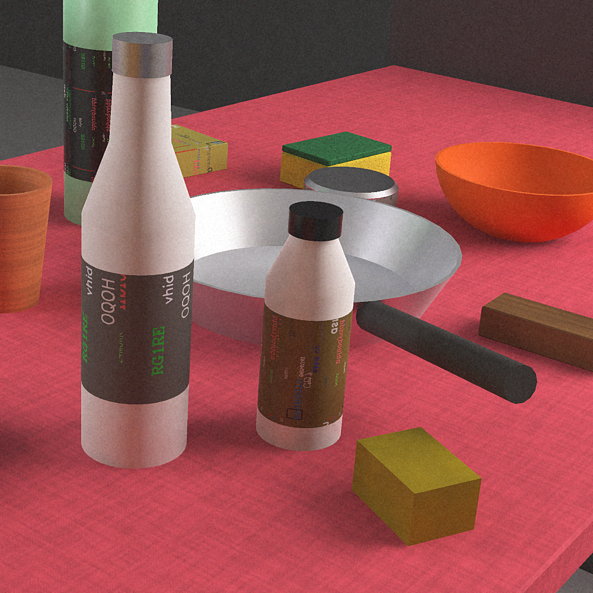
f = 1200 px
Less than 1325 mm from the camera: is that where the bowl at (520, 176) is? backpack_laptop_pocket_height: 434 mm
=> yes
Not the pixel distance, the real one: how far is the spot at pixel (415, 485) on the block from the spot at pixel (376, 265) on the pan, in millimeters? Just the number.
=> 377
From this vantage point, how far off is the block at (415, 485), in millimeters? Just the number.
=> 608
